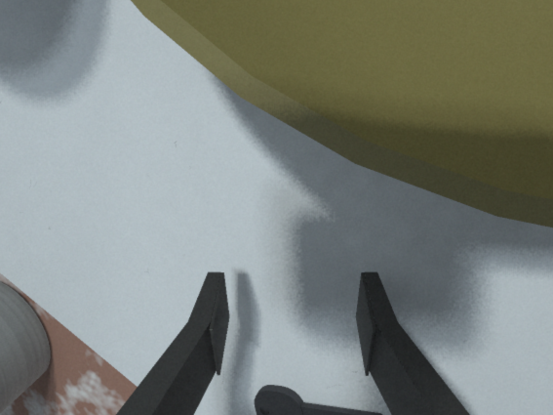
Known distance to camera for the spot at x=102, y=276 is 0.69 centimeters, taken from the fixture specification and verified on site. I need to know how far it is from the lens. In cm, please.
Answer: Roughly 18 centimeters. The 0.69 centimeters figure must have the wrong number or unit.
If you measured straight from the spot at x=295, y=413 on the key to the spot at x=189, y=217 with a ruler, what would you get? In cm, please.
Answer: 8.5 centimeters.
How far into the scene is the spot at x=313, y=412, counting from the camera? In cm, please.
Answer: 15.4 centimeters.
